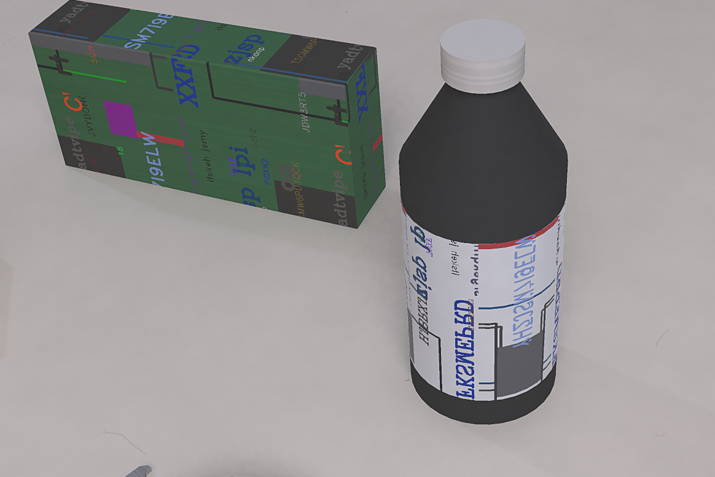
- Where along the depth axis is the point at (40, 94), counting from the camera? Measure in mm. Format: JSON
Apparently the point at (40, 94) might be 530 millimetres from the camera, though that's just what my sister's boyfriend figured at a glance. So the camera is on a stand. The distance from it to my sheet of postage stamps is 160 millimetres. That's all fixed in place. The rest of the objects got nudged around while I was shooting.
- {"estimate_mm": 717}
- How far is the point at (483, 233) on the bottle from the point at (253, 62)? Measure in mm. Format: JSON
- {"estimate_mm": 192}
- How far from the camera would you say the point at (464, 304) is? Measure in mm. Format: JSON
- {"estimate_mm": 439}
